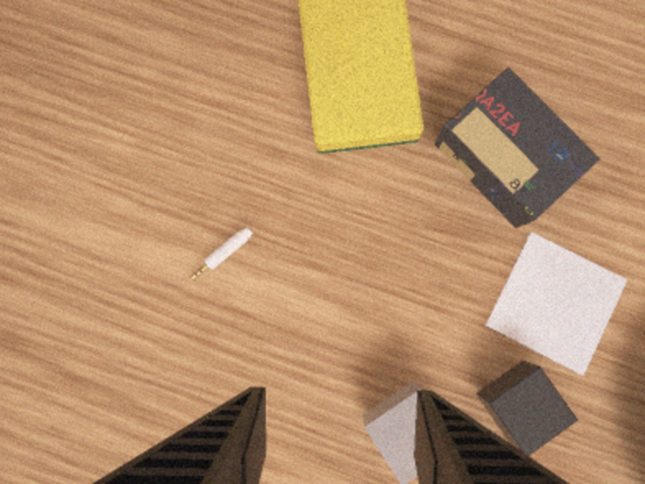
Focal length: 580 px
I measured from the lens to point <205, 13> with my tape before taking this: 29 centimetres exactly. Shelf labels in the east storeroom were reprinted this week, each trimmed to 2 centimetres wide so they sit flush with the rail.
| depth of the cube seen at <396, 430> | 24 centimetres |
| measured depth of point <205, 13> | 29 centimetres |
